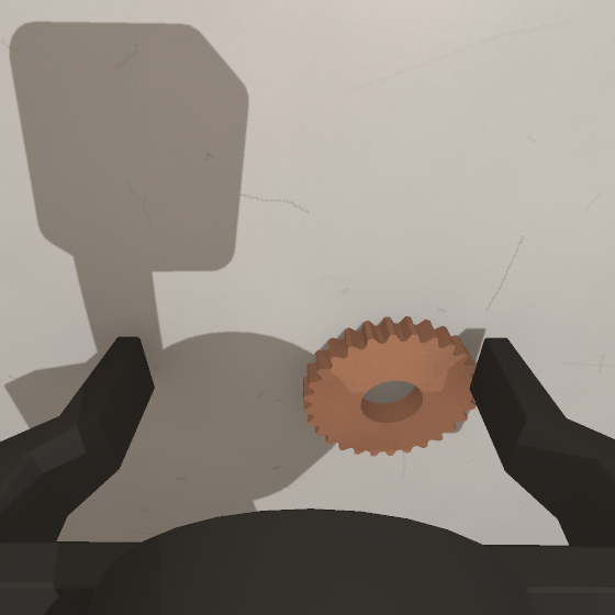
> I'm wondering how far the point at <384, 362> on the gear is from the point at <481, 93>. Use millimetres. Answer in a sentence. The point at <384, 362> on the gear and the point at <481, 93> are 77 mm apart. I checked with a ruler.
The distance from the point at <384, 362> on the gear to the point at <481, 93> is 77 mm.
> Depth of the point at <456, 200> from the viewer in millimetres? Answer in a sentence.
Seen from the camera, the point at <456, 200> lies at a depth of 110 mm.
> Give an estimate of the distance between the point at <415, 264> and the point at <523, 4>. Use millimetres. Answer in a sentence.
The direct distance between the point at <415, 264> and the point at <523, 4> works out to 62 mm.
